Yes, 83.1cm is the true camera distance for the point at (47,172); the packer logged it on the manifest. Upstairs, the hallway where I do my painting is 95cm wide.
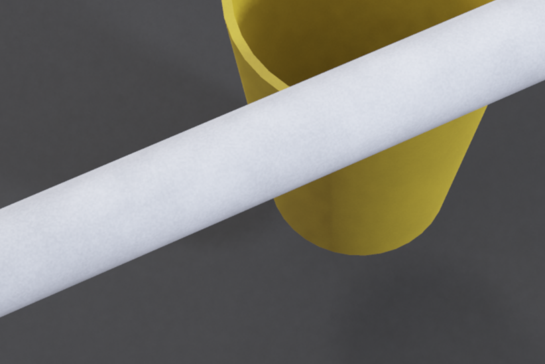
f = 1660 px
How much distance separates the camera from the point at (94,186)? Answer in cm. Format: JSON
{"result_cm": 55}
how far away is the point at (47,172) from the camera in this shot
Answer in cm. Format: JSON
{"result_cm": 83.1}
